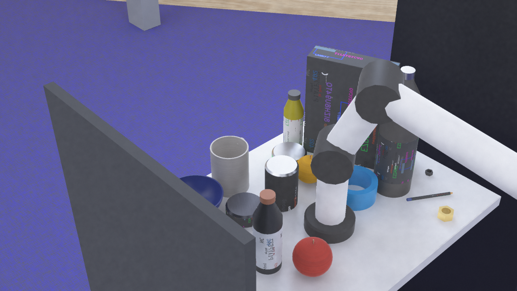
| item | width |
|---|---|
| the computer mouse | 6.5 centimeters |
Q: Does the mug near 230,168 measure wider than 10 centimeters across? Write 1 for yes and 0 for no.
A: 0
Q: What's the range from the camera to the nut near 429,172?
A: 161 centimeters
